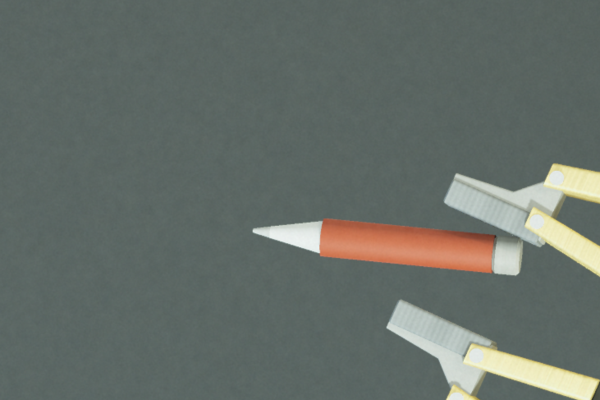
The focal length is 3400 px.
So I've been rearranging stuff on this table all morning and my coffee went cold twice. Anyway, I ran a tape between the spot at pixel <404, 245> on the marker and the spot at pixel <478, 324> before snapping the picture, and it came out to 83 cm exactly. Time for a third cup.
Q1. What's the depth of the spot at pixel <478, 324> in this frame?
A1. 162 cm.

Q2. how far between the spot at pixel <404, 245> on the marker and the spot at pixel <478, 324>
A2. 83 cm.

